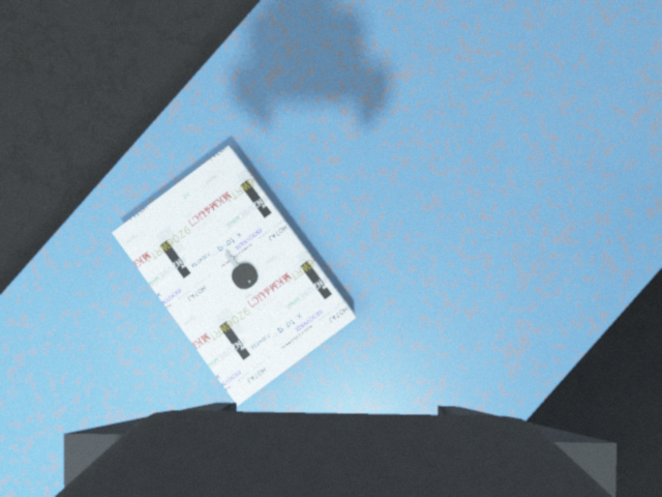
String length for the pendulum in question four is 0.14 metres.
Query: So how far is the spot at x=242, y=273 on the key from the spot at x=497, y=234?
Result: About 0.284 metres
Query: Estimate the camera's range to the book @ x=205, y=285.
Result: About 0.396 metres
